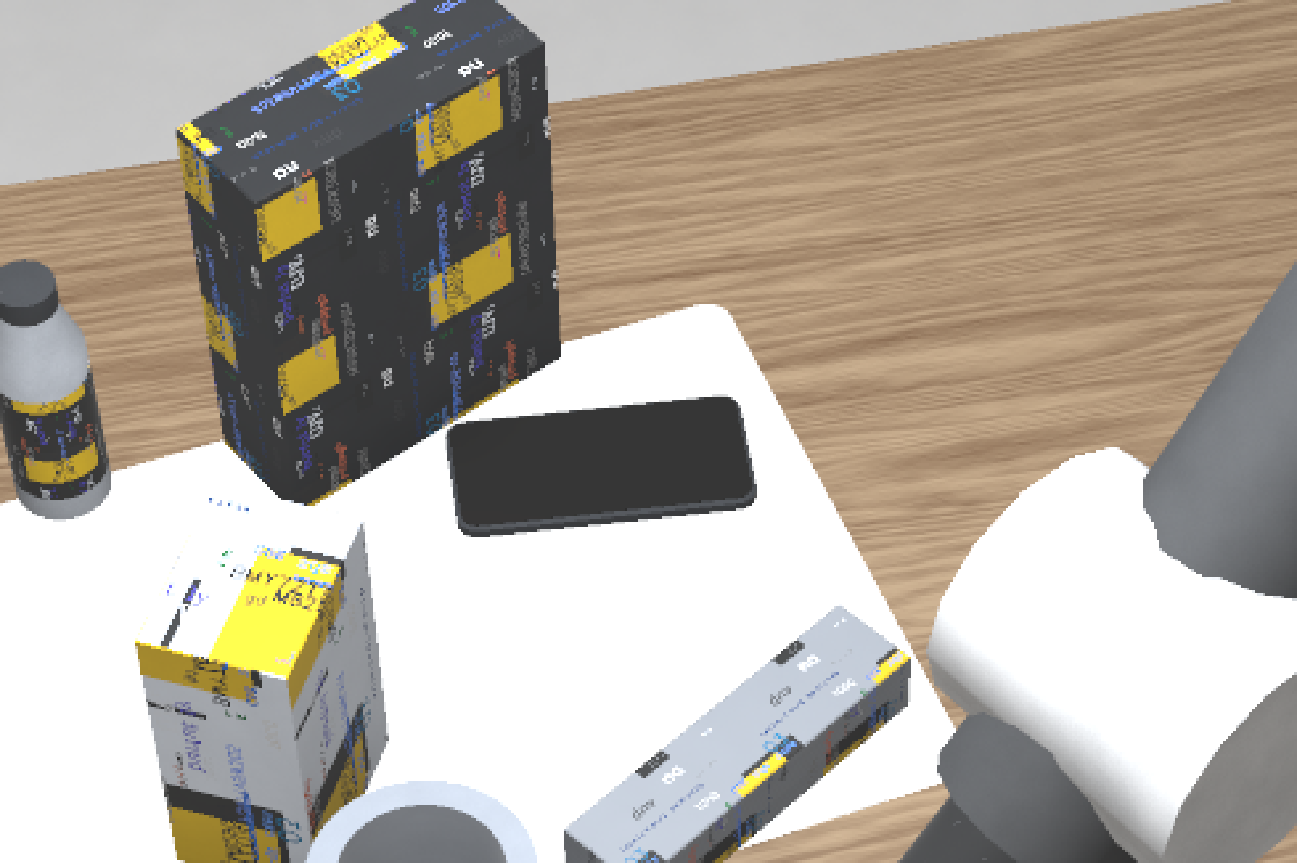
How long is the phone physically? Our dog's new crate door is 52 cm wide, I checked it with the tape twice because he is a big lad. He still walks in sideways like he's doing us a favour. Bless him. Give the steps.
Depth ≈ 199.9 cm
Edges: (452, 481), (747, 450)
Apparent size = sqrt((747 - 452)^2 + (481 - 450)^2) = 297 px
Focal length ≈ 4040 px
Physical size = depth * apparent size / focal length = 199.9 * 297 / 4040 = 14.7 cm
